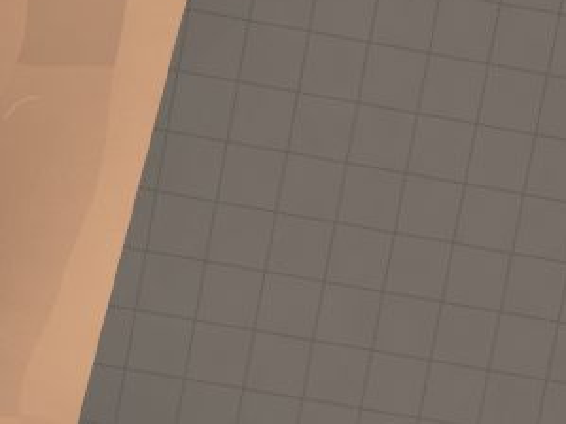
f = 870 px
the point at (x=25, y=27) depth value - 26cm
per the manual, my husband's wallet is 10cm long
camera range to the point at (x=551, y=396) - 30cm
